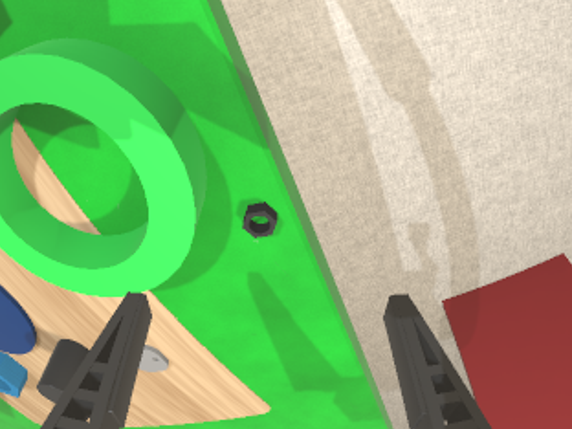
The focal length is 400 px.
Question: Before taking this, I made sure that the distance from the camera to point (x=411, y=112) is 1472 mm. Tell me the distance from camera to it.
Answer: 1472 mm

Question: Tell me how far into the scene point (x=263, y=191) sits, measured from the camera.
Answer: about 221 mm

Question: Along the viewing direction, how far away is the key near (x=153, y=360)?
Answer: about 316 mm

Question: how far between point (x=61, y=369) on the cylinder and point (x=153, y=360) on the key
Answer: about 81 mm

